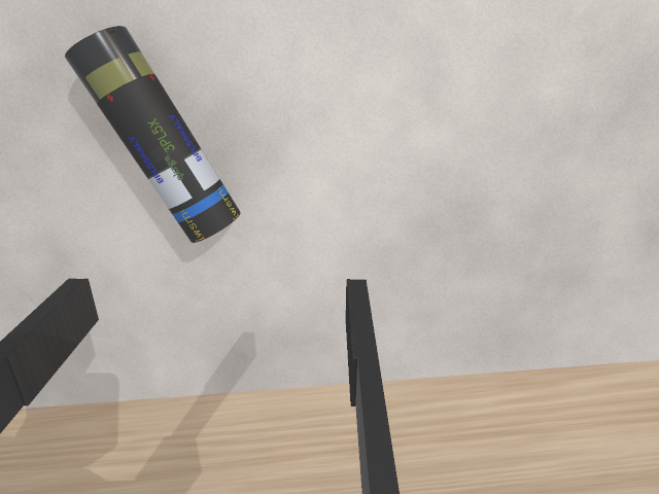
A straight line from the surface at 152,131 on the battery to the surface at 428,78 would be 9.4 centimeters long.
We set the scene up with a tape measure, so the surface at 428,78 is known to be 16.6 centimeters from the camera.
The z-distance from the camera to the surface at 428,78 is 16.6 centimeters.
